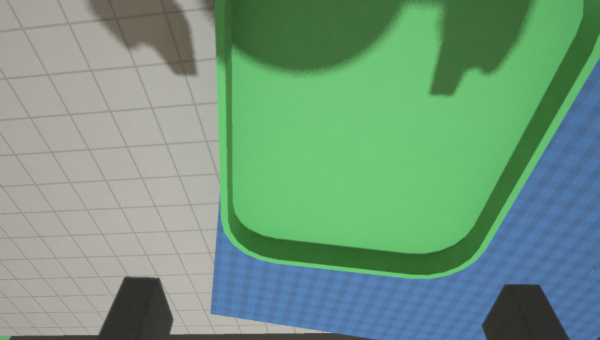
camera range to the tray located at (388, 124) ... 21.8 centimeters.
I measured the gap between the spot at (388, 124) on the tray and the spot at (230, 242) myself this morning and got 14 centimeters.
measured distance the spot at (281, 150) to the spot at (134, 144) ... 8.7 centimeters.
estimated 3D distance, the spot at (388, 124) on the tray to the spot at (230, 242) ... 14 centimeters.
